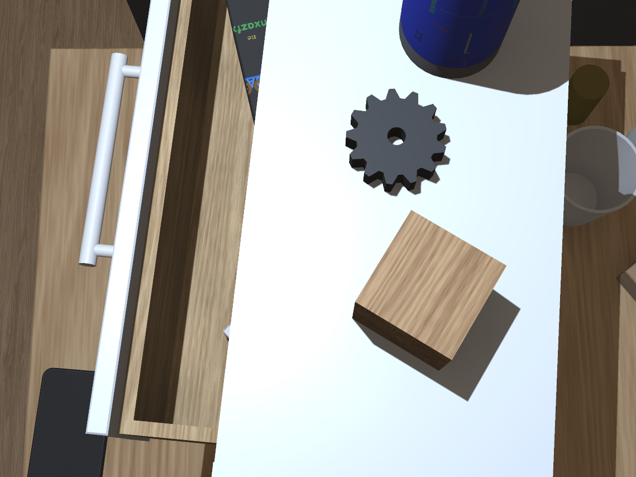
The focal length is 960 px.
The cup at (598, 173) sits 97 cm from the camera.
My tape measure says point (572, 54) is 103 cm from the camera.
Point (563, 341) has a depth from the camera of 96 cm.
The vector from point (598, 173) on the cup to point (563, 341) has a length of 17 cm.
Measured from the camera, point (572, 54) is 103 cm away.
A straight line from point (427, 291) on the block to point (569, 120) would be 60 cm long.
